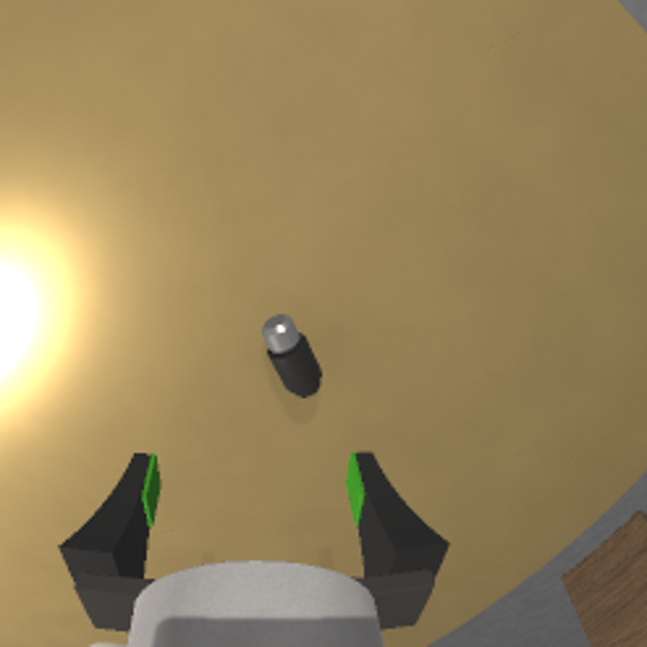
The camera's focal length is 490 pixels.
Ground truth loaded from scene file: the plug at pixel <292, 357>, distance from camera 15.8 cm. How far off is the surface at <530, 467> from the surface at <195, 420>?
16.2 cm
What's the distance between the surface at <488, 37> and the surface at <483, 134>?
3.1 cm
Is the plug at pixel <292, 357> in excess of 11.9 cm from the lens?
Yes
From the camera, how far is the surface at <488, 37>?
12.8 cm
